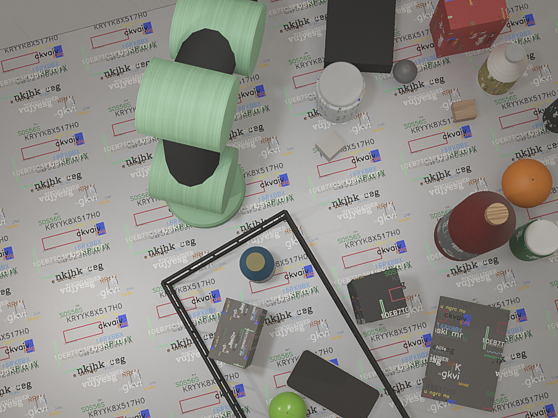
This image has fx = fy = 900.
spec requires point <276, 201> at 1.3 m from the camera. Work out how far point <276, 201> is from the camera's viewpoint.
Roughly 1.57 m.
